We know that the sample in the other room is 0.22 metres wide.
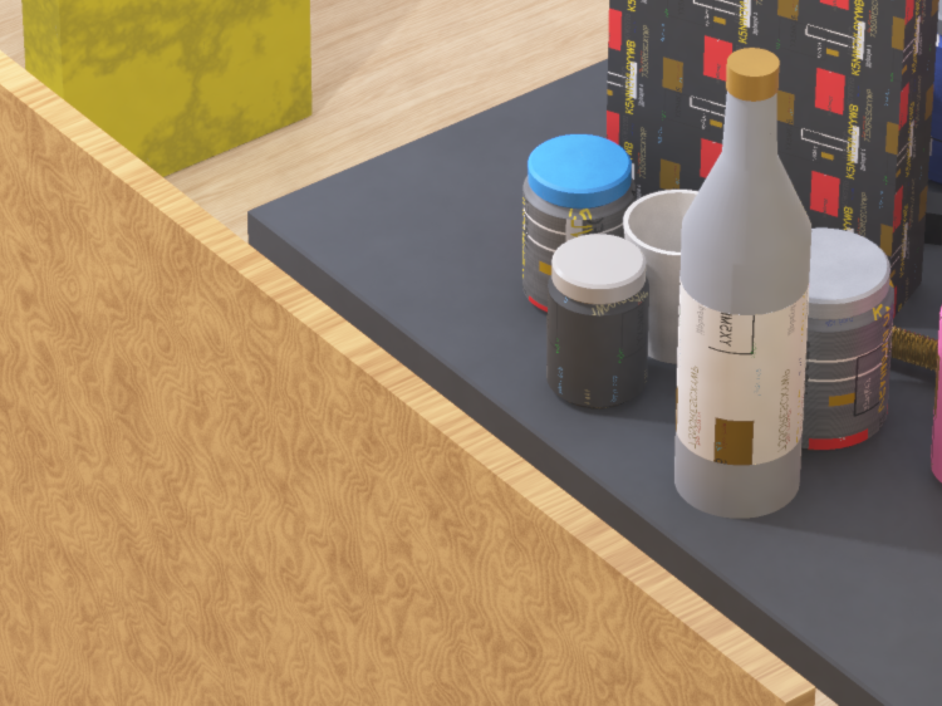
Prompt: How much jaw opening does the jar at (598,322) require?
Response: 0.06 metres.

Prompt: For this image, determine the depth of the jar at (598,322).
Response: 3.18 metres.

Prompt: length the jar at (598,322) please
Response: 0.11 metres.

